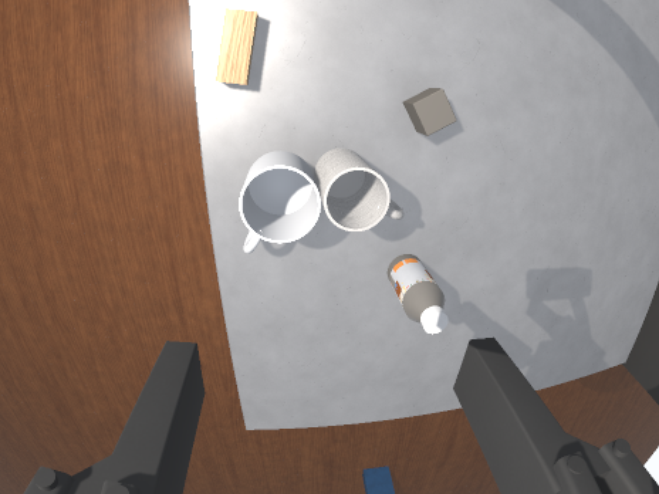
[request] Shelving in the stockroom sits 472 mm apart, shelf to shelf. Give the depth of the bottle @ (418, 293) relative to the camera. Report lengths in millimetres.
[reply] 438
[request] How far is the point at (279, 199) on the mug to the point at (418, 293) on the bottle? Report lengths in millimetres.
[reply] 203
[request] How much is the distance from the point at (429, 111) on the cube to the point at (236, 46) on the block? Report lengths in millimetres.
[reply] 226
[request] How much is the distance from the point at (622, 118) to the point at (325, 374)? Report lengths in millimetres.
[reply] 648
